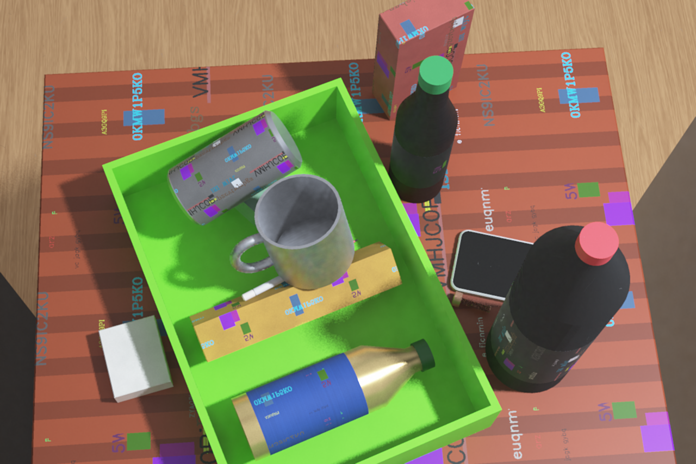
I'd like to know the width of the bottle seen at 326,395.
0.063 m
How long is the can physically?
0.129 m
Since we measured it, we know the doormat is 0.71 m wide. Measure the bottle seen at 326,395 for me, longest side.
0.196 m
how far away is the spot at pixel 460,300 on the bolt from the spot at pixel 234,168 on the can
0.267 m
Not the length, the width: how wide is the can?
0.065 m
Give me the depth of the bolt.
1.148 m
